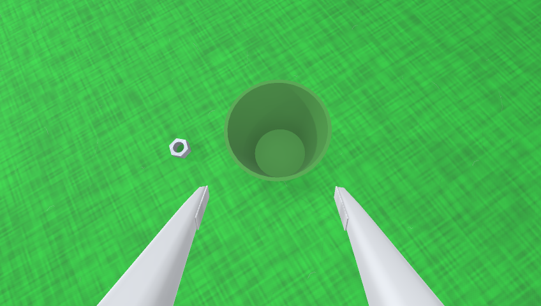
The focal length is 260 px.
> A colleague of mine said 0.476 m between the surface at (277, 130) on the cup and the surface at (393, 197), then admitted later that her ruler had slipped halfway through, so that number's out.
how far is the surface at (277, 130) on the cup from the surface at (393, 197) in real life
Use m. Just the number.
0.141
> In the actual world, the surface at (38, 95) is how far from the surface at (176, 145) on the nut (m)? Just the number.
0.199
